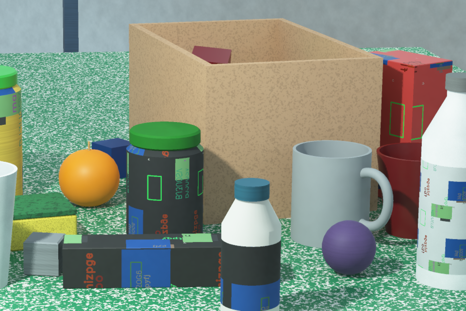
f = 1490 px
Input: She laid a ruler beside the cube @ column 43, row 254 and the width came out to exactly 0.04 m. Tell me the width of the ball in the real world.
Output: 0.06 m
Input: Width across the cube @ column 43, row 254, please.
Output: 0.04 m
